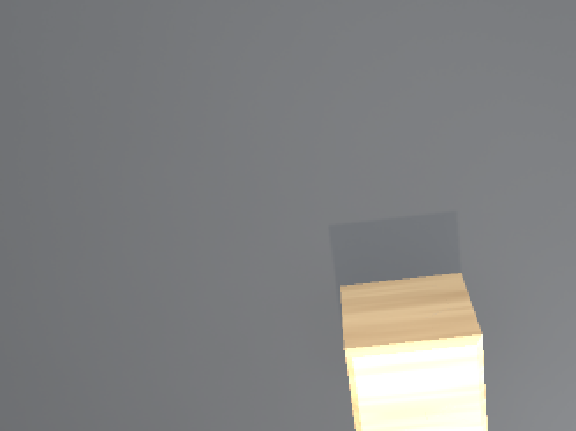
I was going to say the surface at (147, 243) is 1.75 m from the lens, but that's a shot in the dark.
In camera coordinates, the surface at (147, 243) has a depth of 0.21 m.
